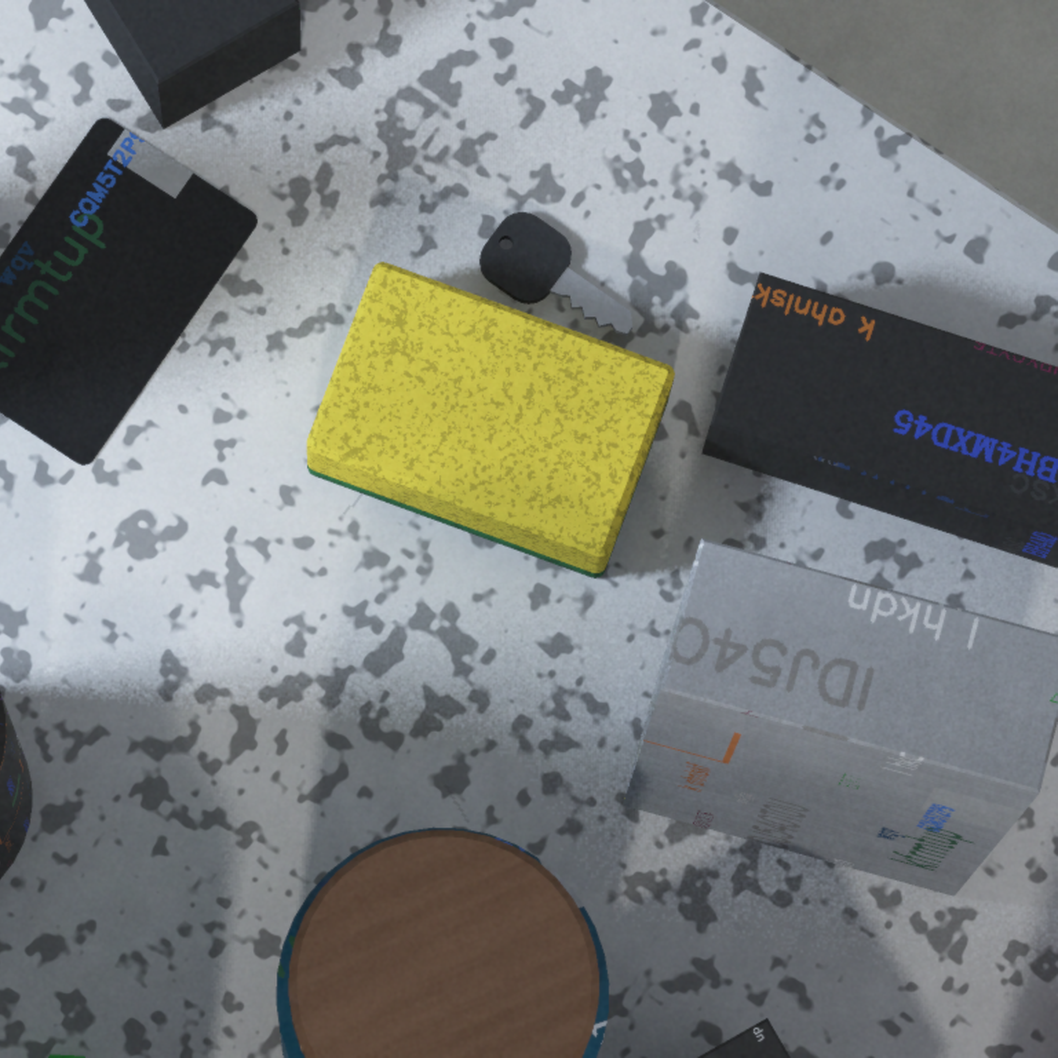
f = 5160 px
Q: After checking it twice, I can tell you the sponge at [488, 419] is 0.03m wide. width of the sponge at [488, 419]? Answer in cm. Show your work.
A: Real size = 3.0 cm, as given
Answer: 3.0 cm
